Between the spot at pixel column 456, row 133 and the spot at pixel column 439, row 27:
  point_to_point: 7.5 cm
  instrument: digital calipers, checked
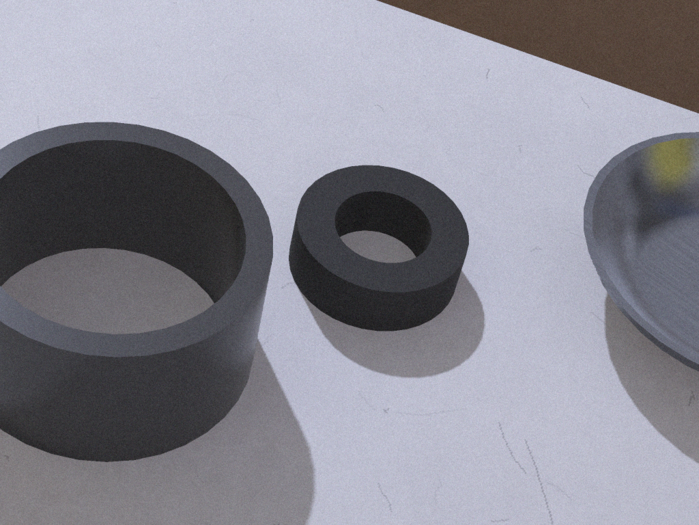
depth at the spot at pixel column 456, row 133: 72.1 cm
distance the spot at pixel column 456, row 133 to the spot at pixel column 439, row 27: 7.5 cm
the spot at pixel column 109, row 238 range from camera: 63.4 cm
